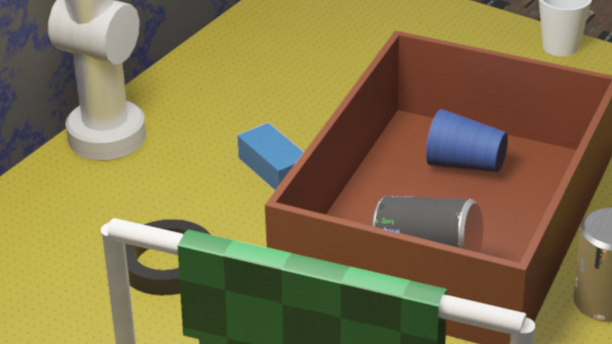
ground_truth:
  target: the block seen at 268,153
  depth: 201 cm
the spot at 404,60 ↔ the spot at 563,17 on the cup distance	27 cm
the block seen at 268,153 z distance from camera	201 cm
